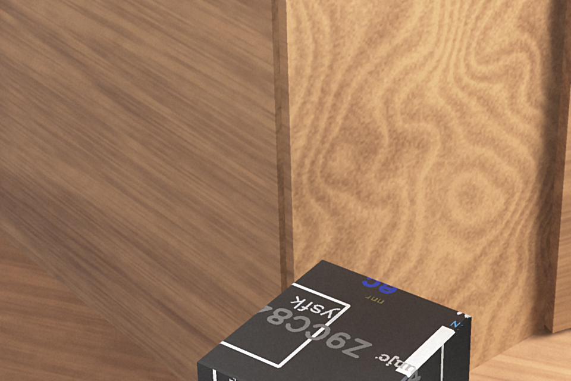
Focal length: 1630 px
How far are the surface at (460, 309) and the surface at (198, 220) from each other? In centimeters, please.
Just about 14.8 centimeters.

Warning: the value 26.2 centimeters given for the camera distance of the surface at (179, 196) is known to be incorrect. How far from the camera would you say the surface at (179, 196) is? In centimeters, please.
That's 79.5 centimeters.

